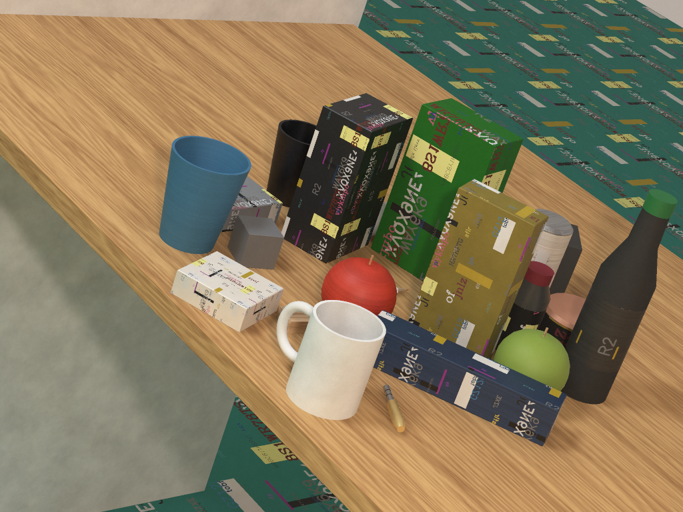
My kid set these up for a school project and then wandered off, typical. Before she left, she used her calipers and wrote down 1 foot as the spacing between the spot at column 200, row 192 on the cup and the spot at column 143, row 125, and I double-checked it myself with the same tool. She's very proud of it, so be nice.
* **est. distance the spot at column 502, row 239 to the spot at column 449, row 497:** 1 foot.
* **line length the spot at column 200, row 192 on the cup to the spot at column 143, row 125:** 1 foot.
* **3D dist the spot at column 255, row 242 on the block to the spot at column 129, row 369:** 3 feet.
